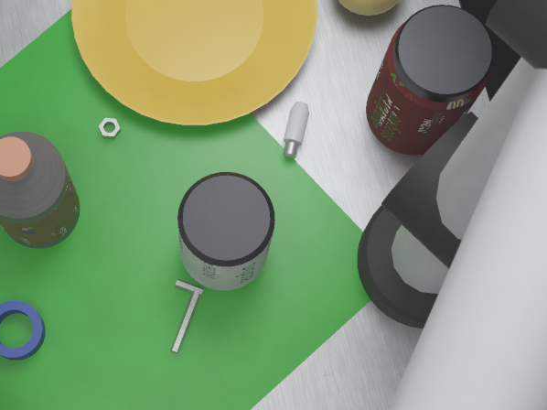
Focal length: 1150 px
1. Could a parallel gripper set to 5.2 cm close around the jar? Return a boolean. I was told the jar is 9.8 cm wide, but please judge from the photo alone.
false
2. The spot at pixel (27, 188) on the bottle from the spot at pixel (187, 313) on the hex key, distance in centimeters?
The segment joining the spot at pixel (27, 188) on the bottle and the spot at pixel (187, 313) on the hex key has a length of 18.4 cm.
